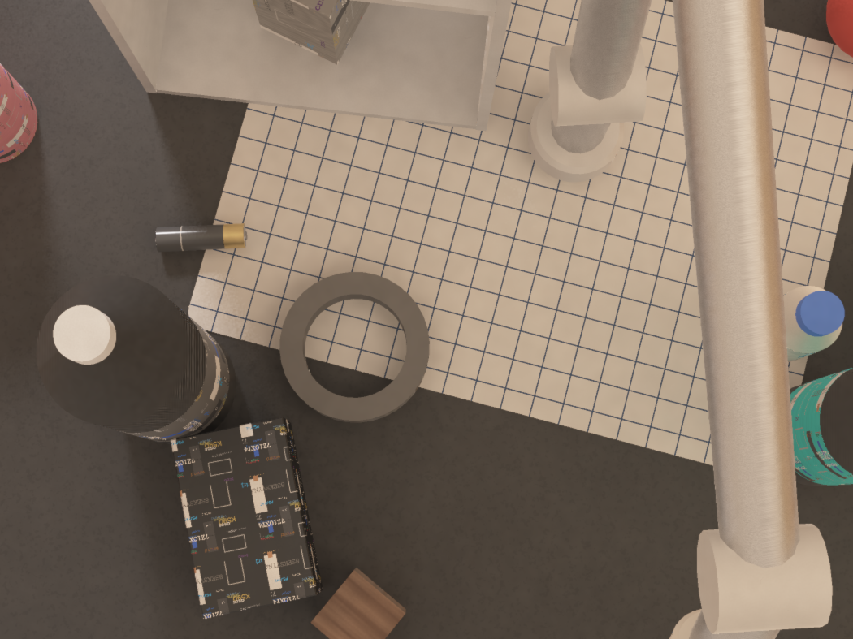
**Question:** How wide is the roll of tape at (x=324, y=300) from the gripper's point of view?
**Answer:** 10.9 cm

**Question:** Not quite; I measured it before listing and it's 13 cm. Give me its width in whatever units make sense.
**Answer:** 13 cm

